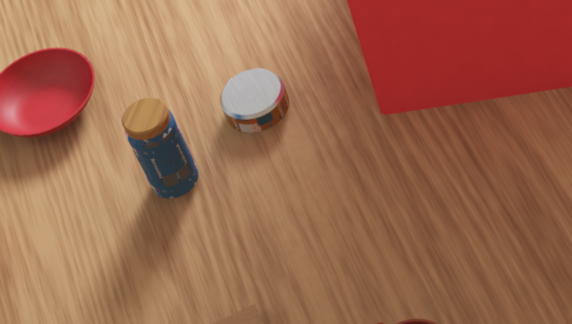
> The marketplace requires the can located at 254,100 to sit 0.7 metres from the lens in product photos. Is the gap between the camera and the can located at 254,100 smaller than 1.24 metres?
no
